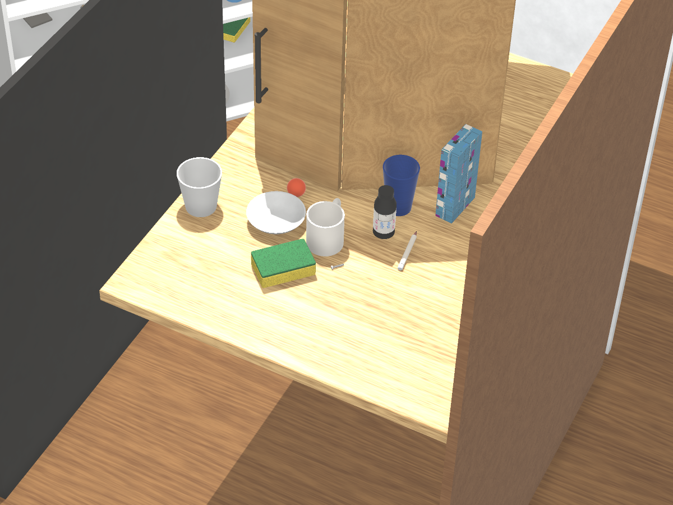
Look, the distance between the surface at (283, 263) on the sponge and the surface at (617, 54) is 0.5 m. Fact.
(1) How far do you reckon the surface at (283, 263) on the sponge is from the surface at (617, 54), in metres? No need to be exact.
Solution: 0.5 m
